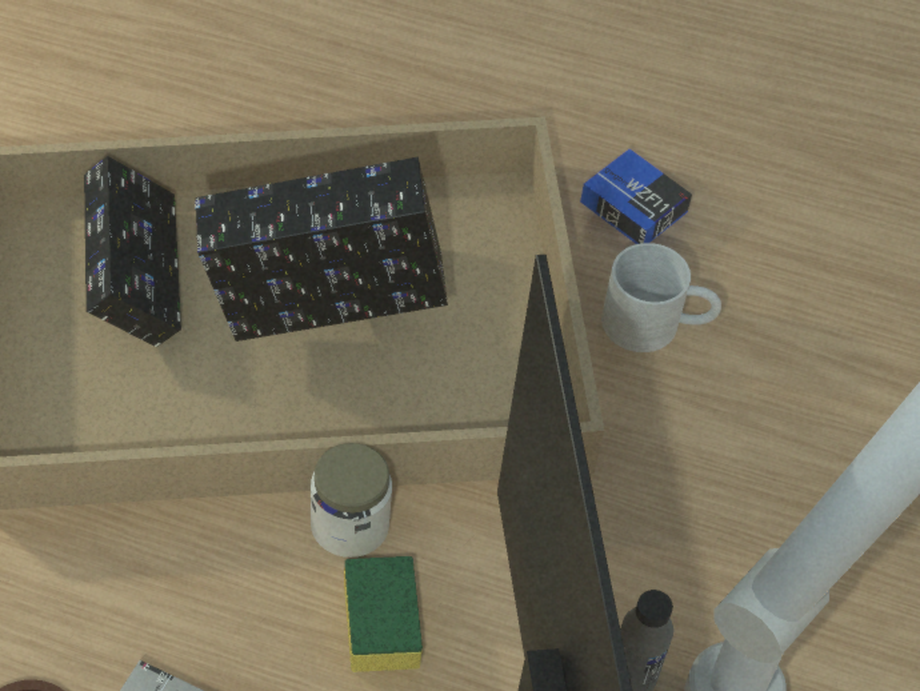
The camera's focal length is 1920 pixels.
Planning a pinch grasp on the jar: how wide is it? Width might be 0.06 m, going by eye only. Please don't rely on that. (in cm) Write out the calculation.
Depth ≈ 176.7 cm
Edge pixels: (311, 500), (390, 500)
Apparent size = 390 − 311 = 79 px
Real size = depth × apparent size ÷ focal length = 176.7 × 79 ÷ 1920 = 7.3 cm
